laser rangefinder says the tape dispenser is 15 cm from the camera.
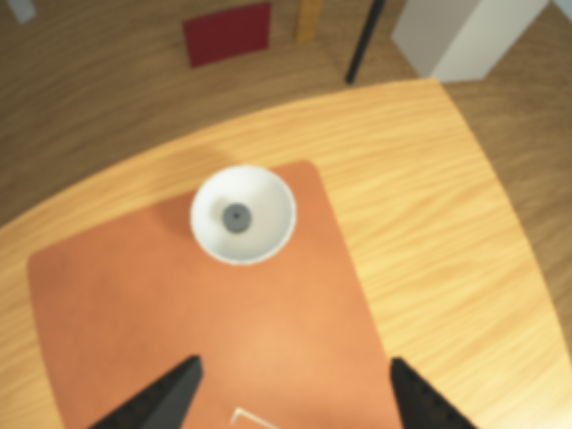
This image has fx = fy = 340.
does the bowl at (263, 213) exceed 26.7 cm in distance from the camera yep
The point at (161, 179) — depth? about 43.7 cm
